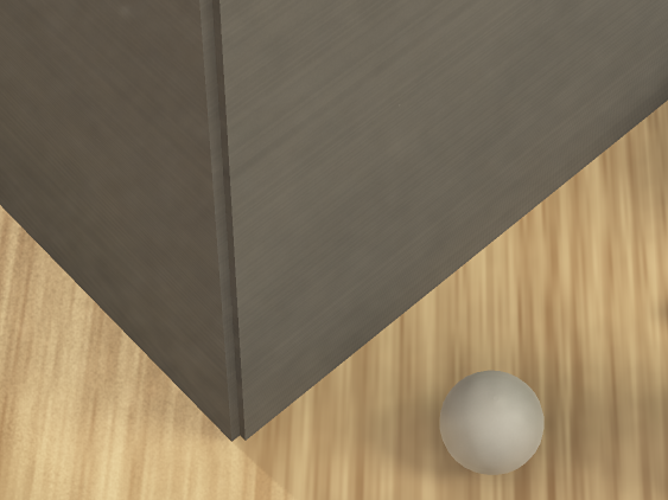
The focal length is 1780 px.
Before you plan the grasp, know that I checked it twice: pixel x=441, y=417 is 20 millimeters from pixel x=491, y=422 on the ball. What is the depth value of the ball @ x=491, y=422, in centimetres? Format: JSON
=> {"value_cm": 56.2}
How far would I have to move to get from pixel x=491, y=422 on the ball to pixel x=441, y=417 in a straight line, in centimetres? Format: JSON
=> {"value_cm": 2}
